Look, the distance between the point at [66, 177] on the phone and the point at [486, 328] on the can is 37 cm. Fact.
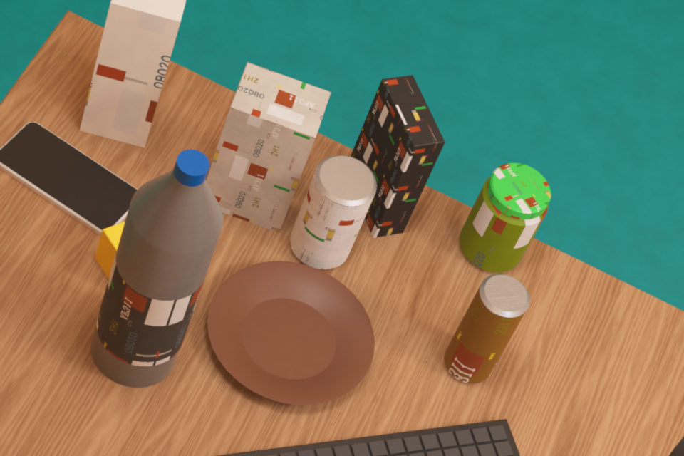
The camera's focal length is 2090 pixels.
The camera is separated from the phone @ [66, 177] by 173 cm.
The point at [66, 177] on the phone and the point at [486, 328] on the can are 37 cm apart.
